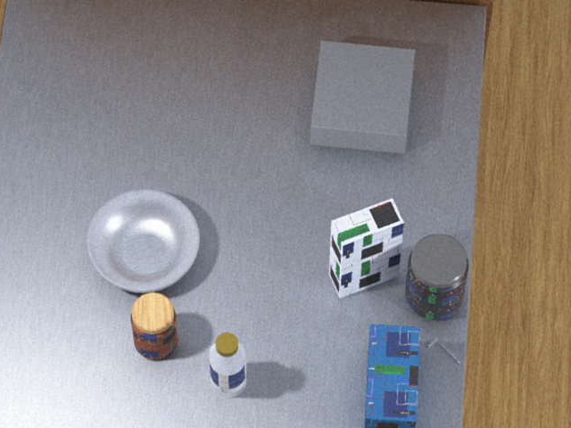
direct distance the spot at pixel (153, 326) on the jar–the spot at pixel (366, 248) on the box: 0.3 m
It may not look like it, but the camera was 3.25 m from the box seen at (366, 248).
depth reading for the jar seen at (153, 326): 3.23 m
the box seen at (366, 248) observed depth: 3.25 m
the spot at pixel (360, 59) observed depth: 3.47 m
